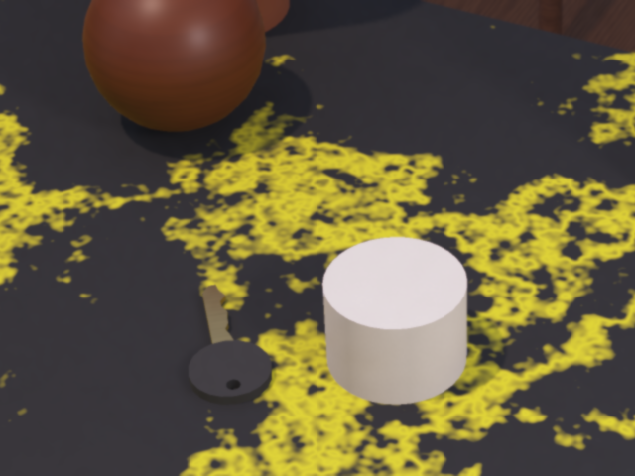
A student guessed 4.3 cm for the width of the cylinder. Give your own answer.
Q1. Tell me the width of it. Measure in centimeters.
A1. Maybe 3.7 cm.

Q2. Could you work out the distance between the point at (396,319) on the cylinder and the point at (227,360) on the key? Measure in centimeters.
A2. ~5.3 cm

